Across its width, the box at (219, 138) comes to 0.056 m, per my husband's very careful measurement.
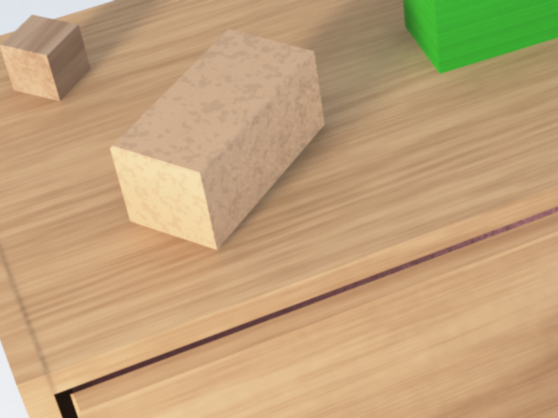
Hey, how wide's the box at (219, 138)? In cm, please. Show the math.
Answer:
Physical span = 5.6 cm (as stated)
Answer: 5.6 cm
